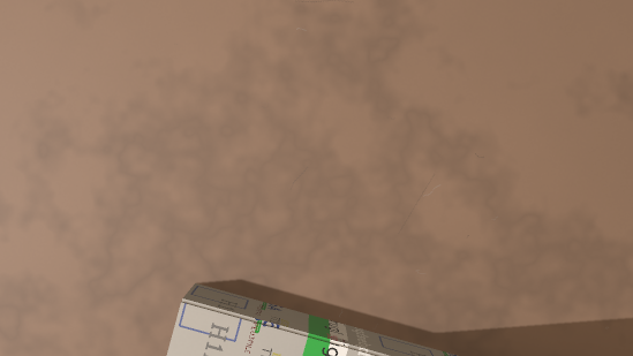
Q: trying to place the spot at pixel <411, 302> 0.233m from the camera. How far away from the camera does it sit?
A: 0.199m.
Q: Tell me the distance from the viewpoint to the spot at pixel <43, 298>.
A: 0.197m.
